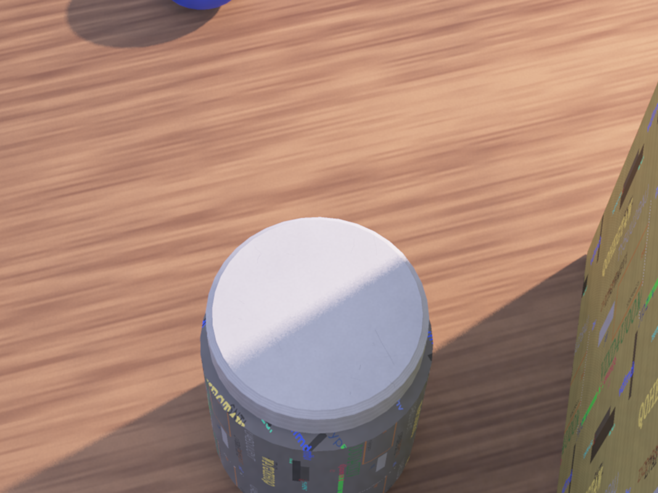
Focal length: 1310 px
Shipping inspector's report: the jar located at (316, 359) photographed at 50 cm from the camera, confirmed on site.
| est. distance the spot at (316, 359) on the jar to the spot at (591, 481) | 11.9 cm |
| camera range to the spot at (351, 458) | 52.6 cm |
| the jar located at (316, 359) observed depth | 50 cm |
